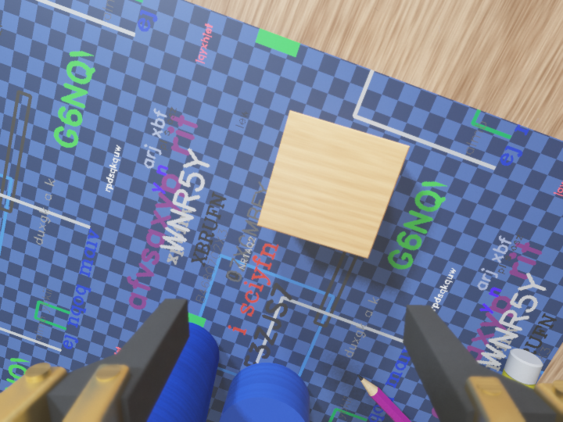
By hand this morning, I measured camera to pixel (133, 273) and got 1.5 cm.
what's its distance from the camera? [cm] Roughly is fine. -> Roughly 23 cm. The 1.5 cm figure must have the wrong number or unit.
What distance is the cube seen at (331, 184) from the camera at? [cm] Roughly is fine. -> Somewhere near 16 cm.
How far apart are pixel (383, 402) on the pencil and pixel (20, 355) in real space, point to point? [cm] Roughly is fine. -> 25 cm
